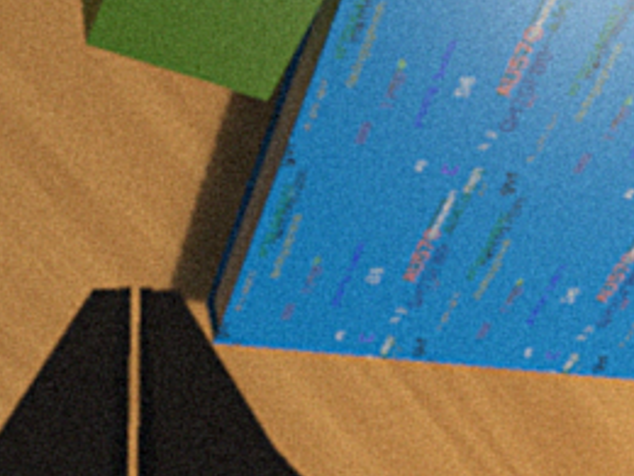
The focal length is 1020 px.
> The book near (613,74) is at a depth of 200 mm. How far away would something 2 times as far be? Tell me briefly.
Going by the figure you gave, it's 400 mm.
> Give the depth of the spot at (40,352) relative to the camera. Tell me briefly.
The depth is 232 mm.
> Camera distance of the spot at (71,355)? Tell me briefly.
82 mm.
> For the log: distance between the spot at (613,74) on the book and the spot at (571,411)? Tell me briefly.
I get 119 mm.
